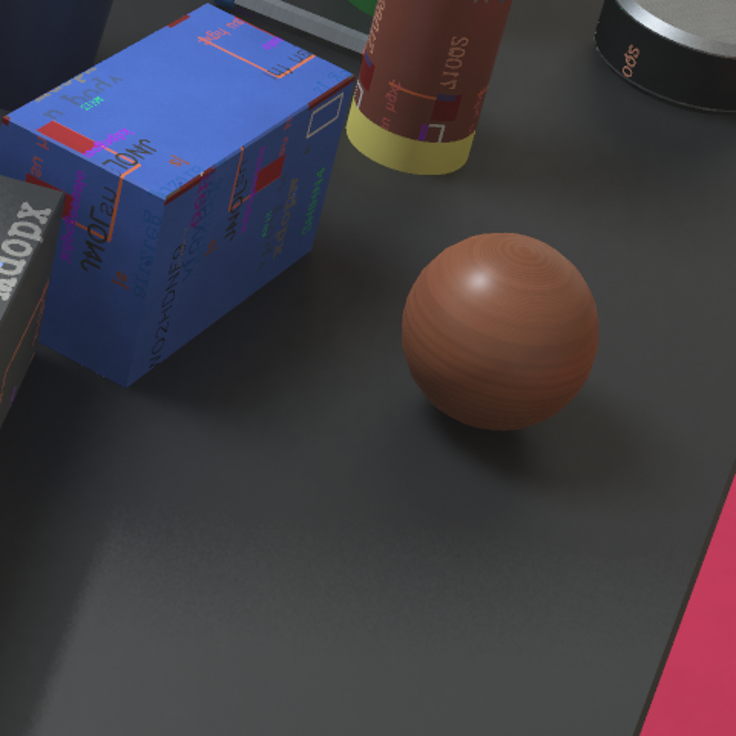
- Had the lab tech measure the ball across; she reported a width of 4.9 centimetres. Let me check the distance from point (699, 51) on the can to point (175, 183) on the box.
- approximately 25.6 centimetres
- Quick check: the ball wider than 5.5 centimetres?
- no
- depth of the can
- approximately 83.5 centimetres
